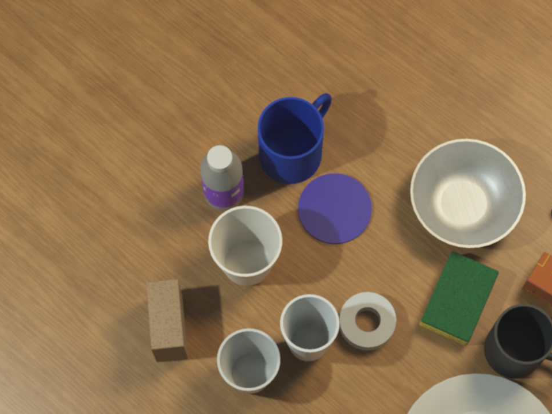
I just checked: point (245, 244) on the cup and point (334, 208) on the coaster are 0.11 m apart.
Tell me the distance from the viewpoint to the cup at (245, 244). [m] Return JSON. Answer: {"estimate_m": 1.57}
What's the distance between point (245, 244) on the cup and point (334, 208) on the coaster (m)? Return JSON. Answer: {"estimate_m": 0.11}
